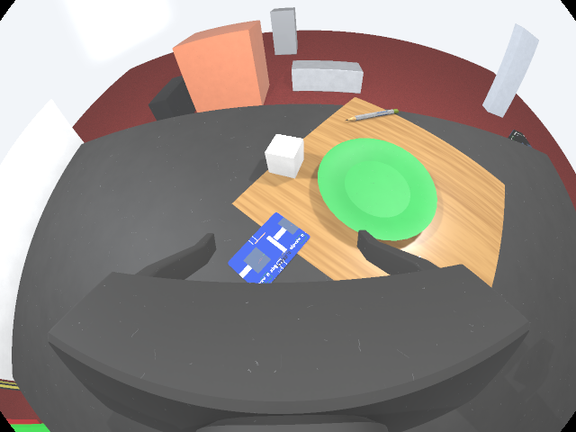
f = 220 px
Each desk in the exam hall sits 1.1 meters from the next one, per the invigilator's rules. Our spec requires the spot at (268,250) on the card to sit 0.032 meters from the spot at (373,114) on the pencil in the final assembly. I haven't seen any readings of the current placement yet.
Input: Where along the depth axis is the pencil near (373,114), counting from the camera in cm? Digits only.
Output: 34.5
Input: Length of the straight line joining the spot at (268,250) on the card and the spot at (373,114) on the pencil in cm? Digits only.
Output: 30.5
